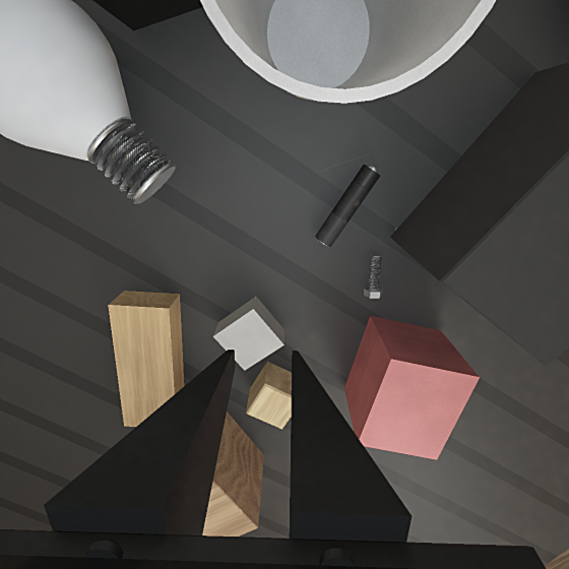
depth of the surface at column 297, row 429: 3 in
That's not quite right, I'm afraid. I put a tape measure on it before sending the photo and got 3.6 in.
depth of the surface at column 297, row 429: 3.6 in
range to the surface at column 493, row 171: 6.8 in
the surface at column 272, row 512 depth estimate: 13 in
